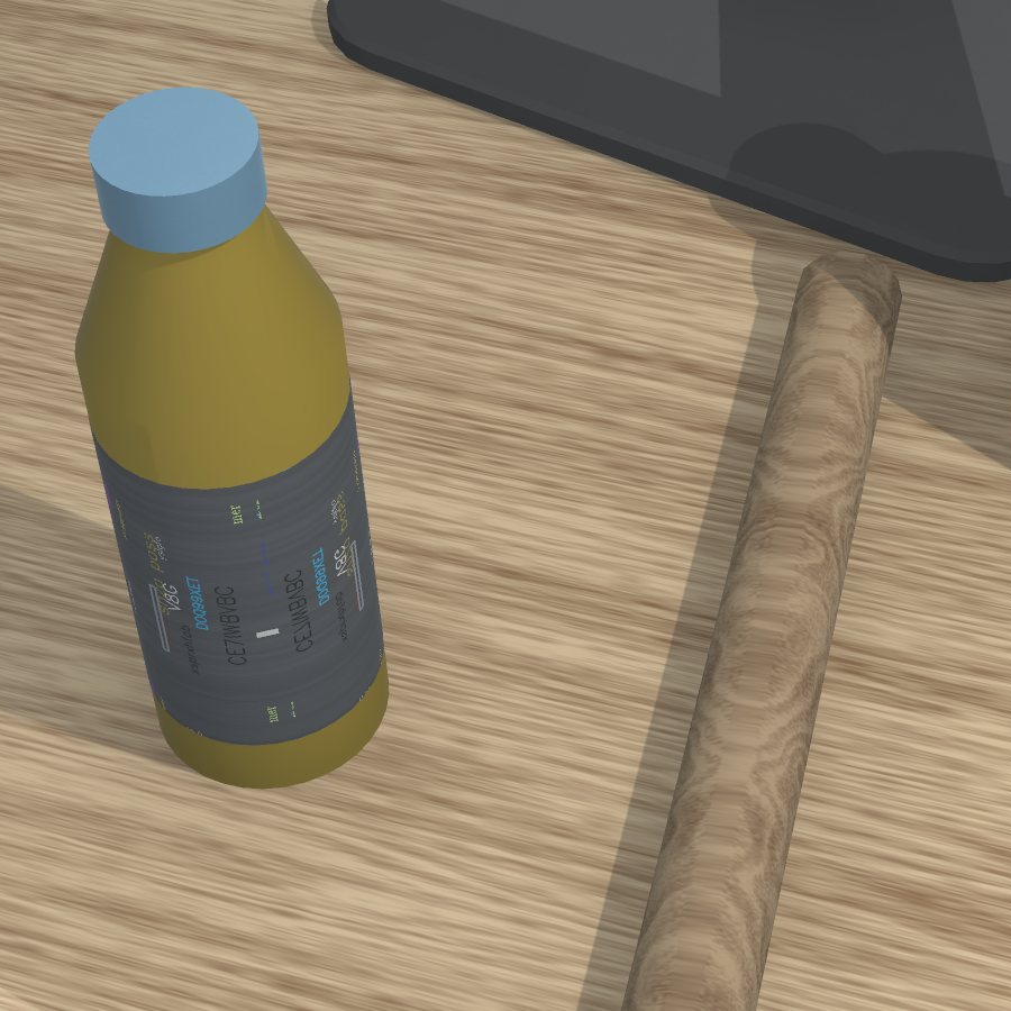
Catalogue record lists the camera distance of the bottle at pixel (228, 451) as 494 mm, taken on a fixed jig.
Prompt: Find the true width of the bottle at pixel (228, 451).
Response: 49 mm

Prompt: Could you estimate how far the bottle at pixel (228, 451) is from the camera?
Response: Depth: 494 mm.

